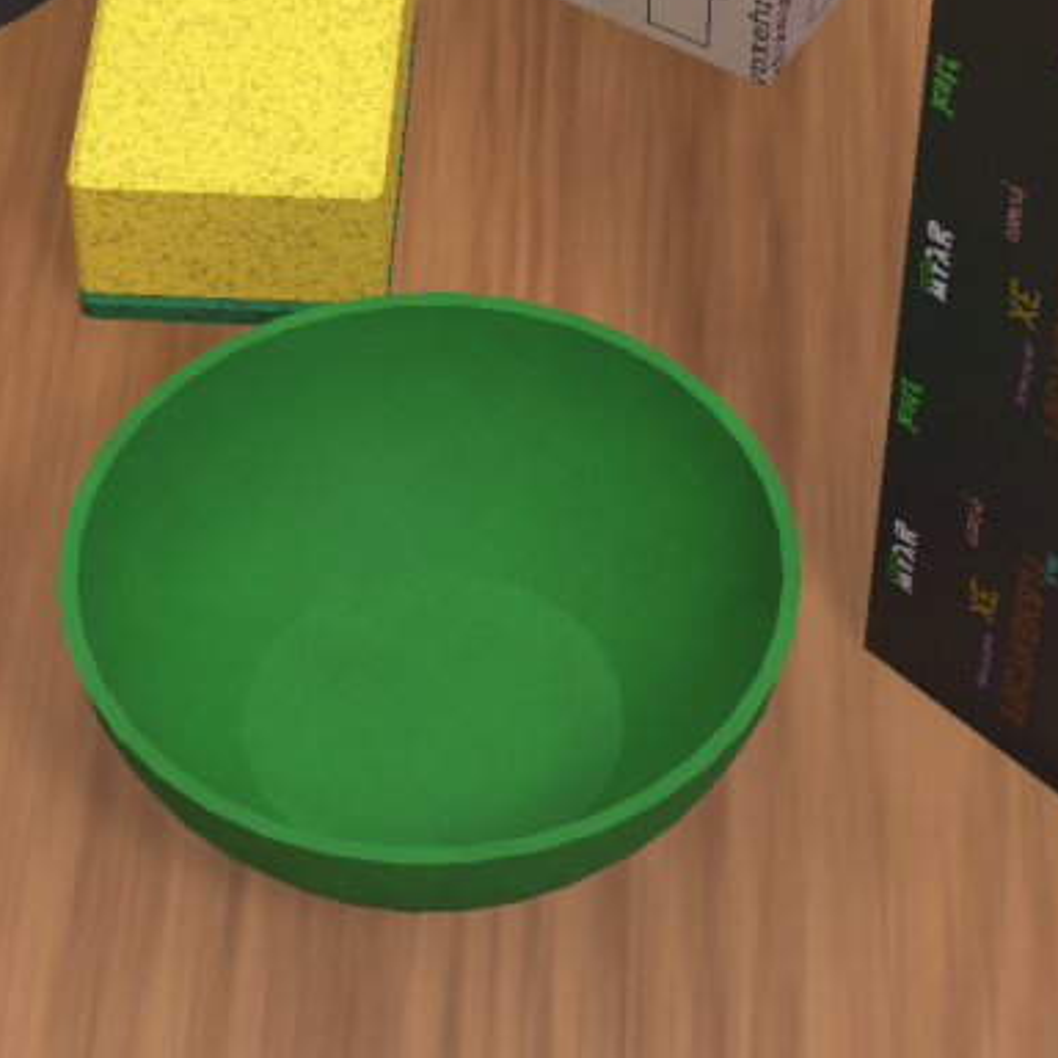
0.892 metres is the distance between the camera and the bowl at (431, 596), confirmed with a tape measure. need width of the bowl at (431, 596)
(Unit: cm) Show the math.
Depth = 89.2 cm (from the question)
Edges: (61, 602), (797, 602)
Size in pixels = 797 - 61 = 736 px
Focal length ~ 4150 px
Actual size = depth * size in pixels / focal length = 89.2 * 736 / 4150 = 15.8 cm
